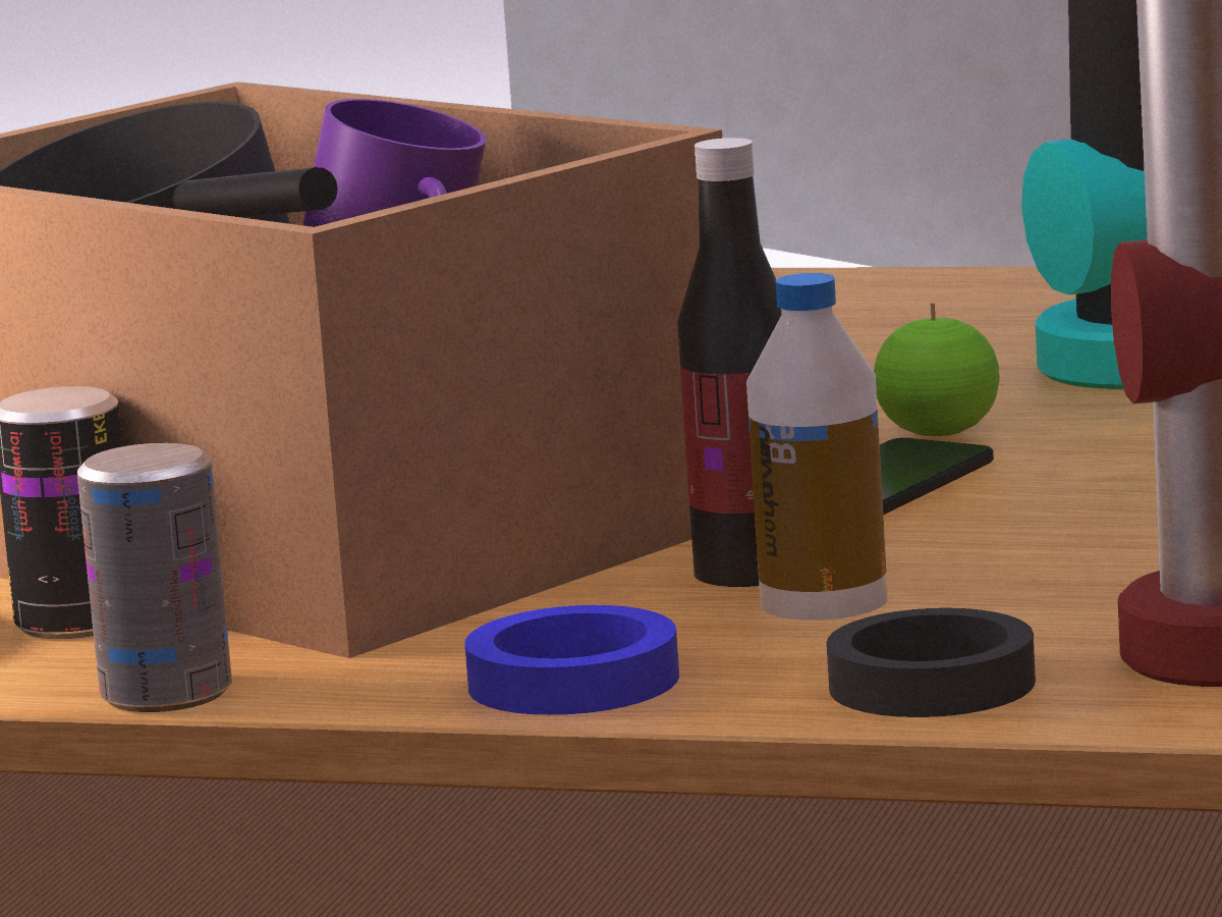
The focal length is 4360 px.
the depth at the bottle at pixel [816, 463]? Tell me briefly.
The bottle at pixel [816, 463] has a depth from the camera of 2.2 metres.
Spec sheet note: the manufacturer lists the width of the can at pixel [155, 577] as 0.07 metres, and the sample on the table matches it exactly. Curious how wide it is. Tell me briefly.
The can at pixel [155, 577] has a width of 0.07 metres.
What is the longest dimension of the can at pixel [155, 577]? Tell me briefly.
The true length of the can at pixel [155, 577], not its pixel size, is 0.14 metres.
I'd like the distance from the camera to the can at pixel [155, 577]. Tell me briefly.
The can at pixel [155, 577] sits 2.3 metres from the camera.
